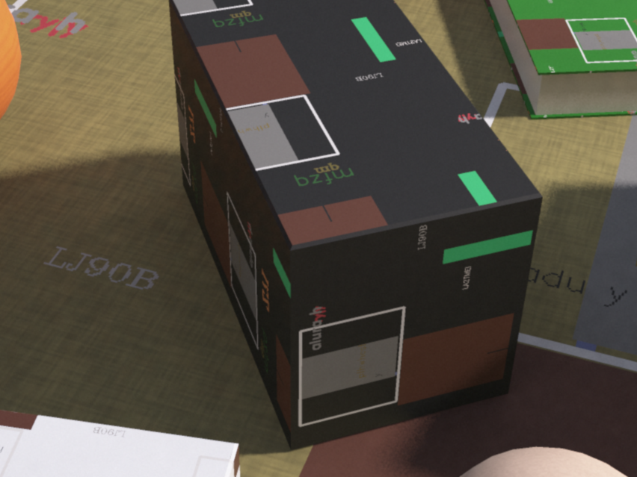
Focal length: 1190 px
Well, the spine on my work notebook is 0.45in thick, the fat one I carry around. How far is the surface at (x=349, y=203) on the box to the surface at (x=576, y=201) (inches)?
5.6in.
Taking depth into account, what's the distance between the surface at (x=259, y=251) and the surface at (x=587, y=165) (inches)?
6.3in.
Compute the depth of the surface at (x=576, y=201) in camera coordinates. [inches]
15.8in.
